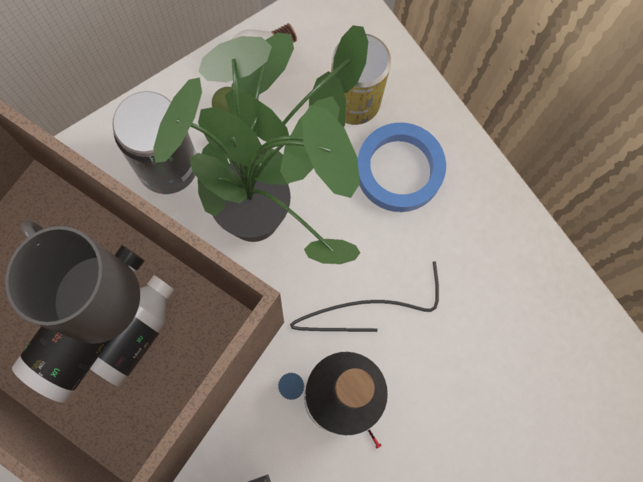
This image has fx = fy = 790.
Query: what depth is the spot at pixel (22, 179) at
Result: Around 38 inches.
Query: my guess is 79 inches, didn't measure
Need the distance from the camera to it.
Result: Around 38 inches.
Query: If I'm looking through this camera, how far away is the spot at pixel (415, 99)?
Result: Around 39 inches.
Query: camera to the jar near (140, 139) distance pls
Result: Around 32 inches.
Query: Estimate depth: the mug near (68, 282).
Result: Around 32 inches.
